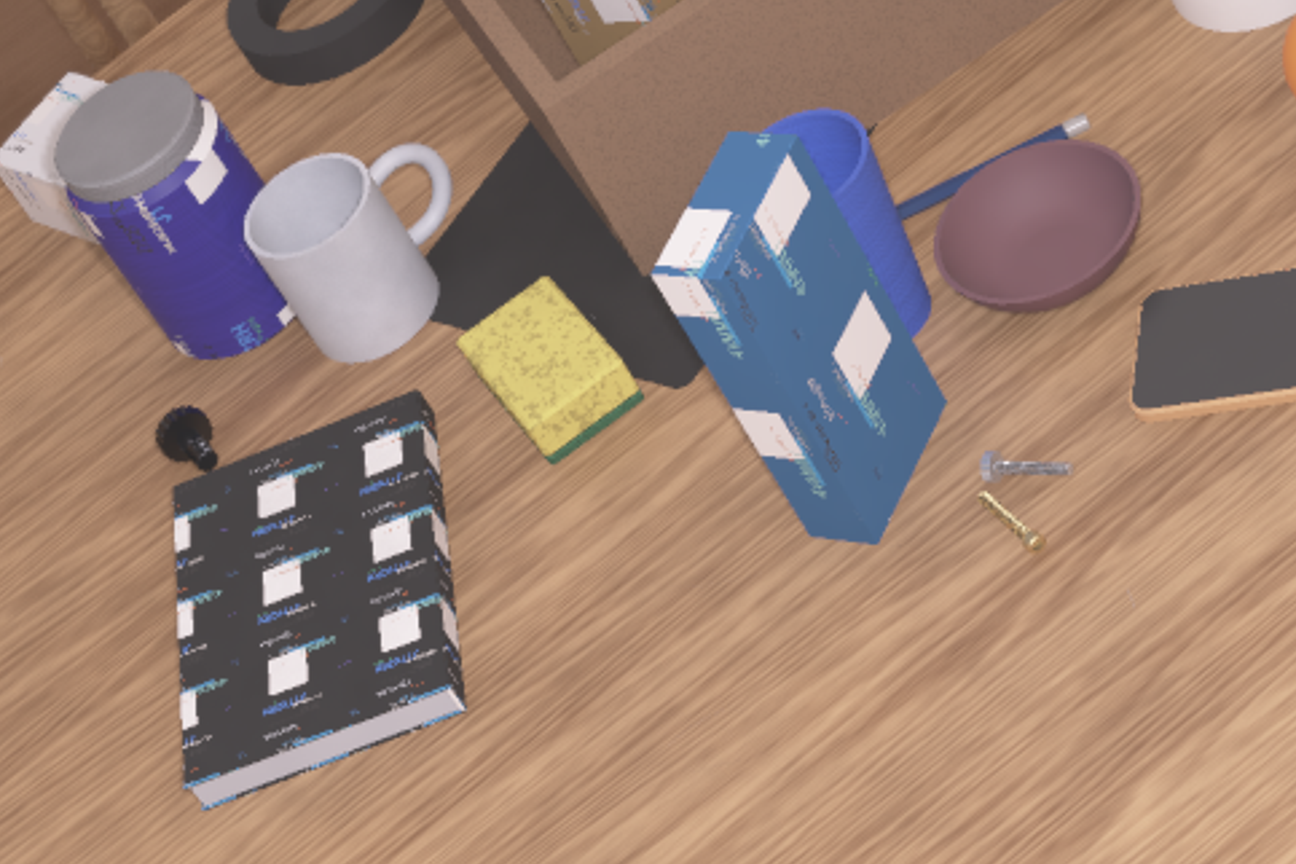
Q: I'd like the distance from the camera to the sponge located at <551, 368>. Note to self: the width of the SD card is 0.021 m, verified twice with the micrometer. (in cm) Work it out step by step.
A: True size ≈ 5.6 cm
Endpoints: (503, 407), (595, 333)
Apparent size = √((595 - 503)² + (407 - 333)²) = 118 px
Focal length ≈ 4260 px
Distance = focal length · true size / apparent size = 4260 · 5.6 / 118 = 202.2 cm
